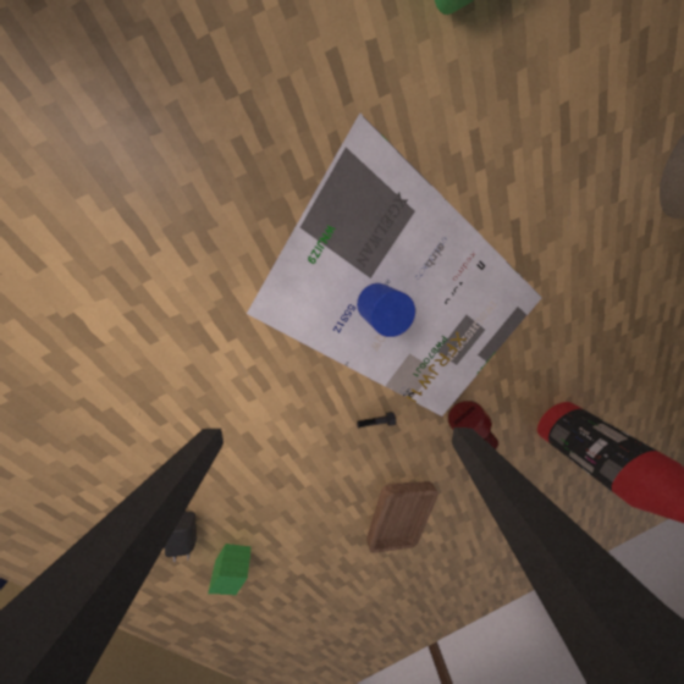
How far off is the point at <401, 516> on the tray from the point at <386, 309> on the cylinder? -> 30.3 centimetres
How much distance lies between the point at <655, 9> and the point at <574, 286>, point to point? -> 19.2 centimetres
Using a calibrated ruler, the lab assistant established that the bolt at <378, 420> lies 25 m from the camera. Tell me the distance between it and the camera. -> It looks closer to 24.7 centimetres, so I'd double-check that 25 m.
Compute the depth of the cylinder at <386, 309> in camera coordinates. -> 15.6 centimetres
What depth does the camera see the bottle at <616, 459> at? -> 24.3 centimetres
